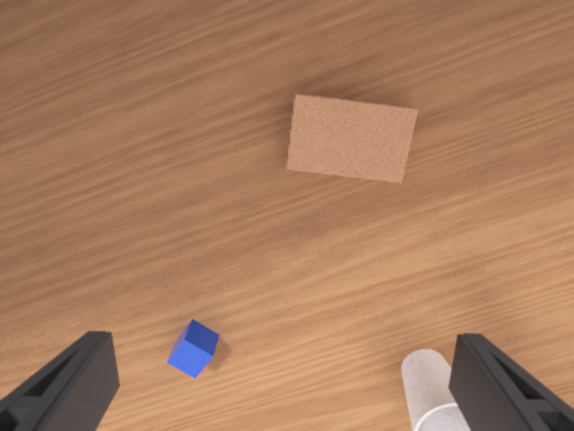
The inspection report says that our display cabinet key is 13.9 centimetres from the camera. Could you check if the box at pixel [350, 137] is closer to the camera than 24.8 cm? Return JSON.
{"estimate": false}
